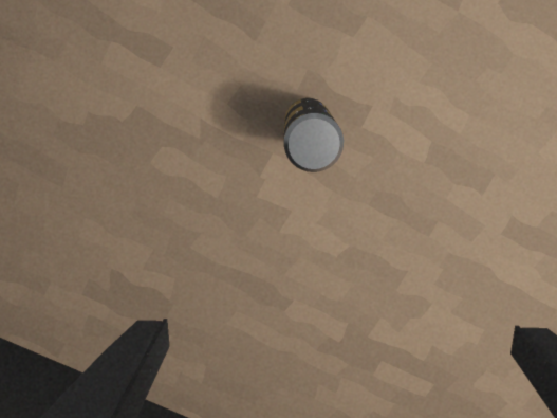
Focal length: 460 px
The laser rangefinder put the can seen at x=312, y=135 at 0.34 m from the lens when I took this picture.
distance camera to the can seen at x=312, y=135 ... 0.34 m
